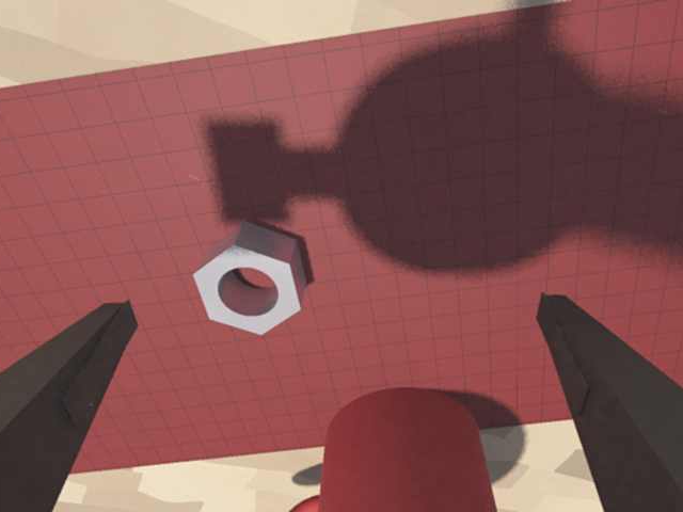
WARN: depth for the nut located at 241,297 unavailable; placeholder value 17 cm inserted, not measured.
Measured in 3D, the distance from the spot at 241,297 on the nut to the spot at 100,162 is 8 cm.
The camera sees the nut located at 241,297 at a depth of 22 cm.
